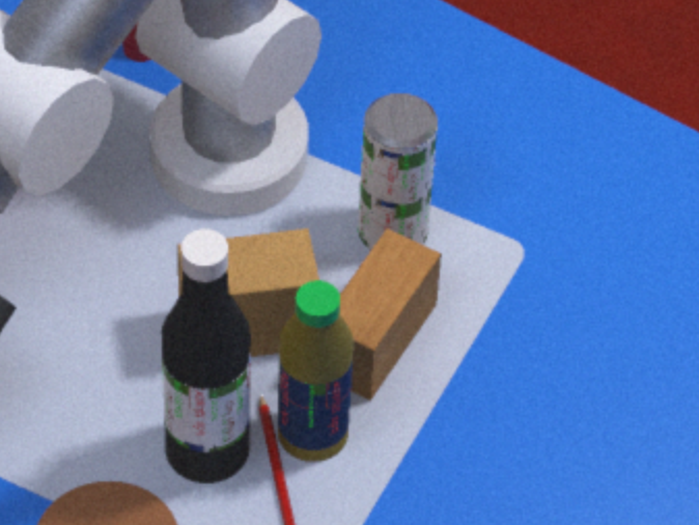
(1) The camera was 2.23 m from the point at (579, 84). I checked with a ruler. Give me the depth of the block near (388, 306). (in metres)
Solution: 2.01 m.
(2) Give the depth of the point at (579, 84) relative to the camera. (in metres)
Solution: 2.23 m.
